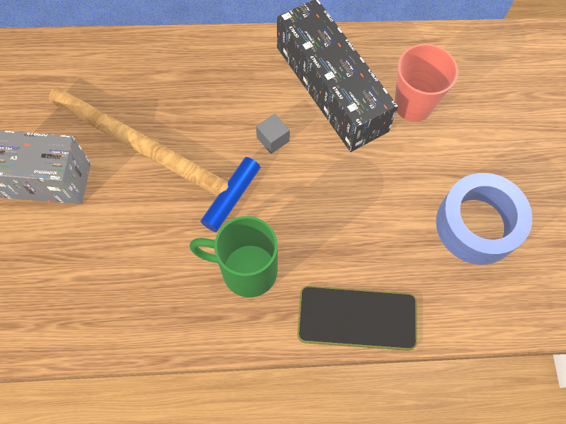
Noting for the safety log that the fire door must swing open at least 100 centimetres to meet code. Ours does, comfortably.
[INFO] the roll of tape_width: 12 centimetres
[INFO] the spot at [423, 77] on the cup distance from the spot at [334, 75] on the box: 14 centimetres
